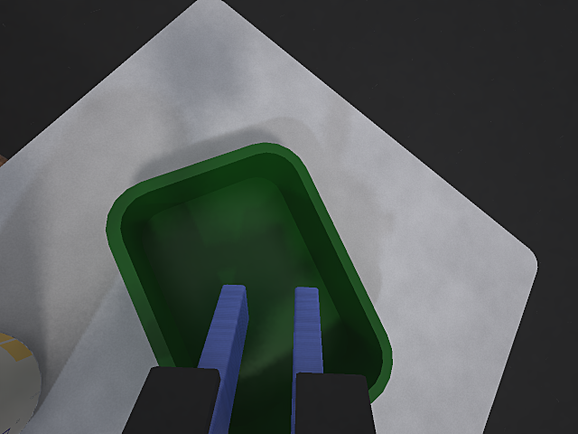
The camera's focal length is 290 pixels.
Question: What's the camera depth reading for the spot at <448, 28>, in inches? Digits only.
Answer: 45.6

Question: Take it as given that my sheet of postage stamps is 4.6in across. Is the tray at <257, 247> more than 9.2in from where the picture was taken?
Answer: No

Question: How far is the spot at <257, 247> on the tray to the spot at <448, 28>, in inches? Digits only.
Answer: 56.3

